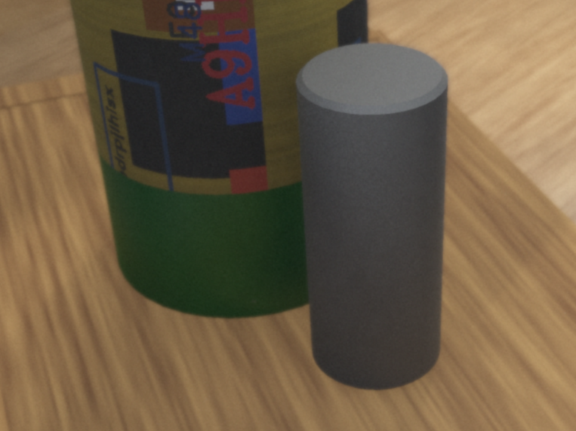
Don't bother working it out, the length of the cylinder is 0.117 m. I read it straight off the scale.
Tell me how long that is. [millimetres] 117mm
